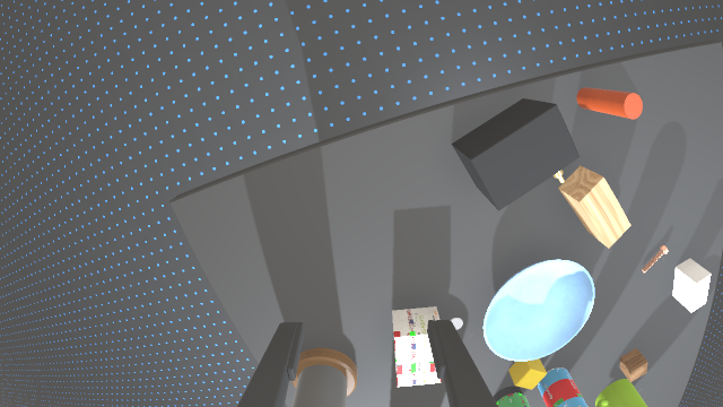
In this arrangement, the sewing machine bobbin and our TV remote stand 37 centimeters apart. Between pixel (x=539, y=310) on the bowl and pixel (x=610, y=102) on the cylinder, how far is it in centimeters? 27.3 cm
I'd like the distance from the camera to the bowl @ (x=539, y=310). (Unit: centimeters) 41.7 cm
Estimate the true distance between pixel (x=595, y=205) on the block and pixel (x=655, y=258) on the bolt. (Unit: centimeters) 19.5 cm
